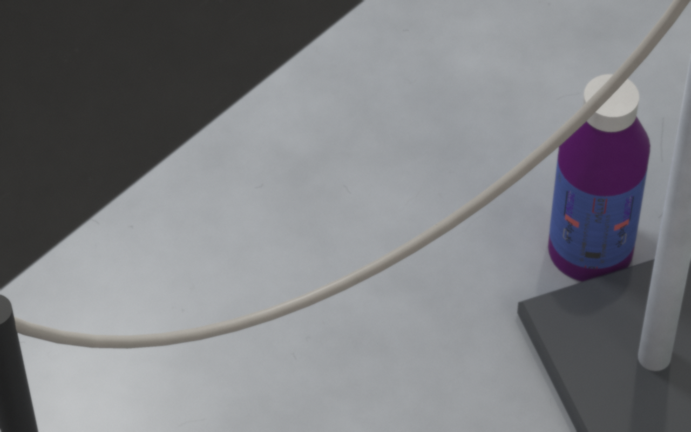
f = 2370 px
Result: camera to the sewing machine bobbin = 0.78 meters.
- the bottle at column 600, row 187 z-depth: 1.32 meters
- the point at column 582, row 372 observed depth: 1.34 meters
